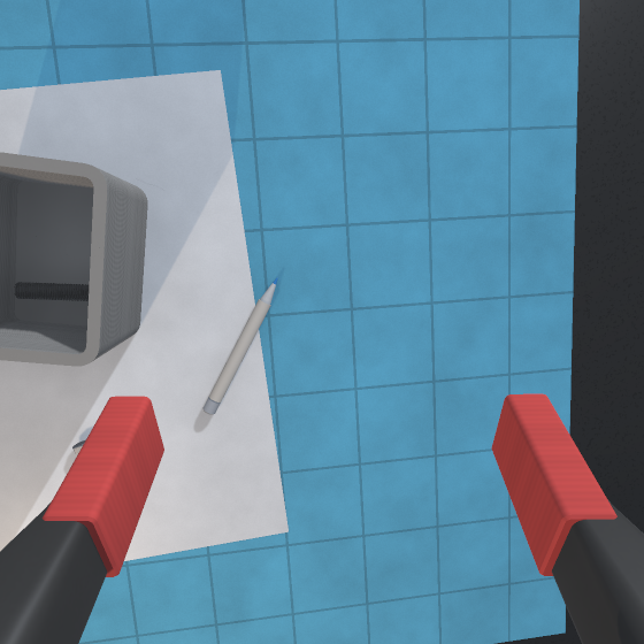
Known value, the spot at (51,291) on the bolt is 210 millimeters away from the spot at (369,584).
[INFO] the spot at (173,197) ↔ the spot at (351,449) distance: 145 millimeters.
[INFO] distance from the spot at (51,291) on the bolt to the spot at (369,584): 210 millimeters.
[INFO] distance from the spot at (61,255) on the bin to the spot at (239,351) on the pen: 87 millimeters.
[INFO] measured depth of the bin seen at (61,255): 205 millimeters.
